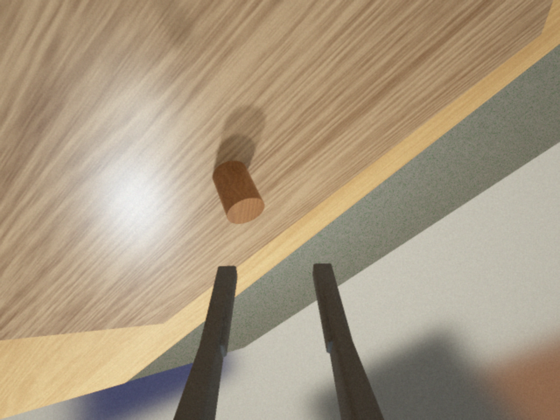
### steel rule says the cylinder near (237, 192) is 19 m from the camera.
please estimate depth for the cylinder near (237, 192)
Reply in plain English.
Roughly 19.2 cm. The 19 m figure must have the wrong number or unit.

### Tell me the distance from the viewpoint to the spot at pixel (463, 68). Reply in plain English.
The camera is 24.1 cm from the spot at pixel (463, 68).

